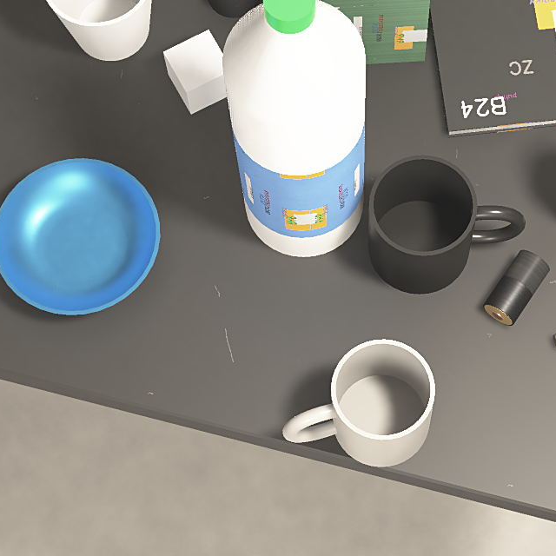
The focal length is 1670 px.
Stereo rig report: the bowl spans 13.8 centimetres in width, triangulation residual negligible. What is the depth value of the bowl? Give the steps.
Real size = 13.8 cm (from the question)
Edges: (18, 295), (134, 178)
Size in pixels = √((134 − 18)² + (295 − 178)²) = 165 px
Distance = focal length × real size / size in pixels = 1670 × 13.8 / 165 = 139.7 cm
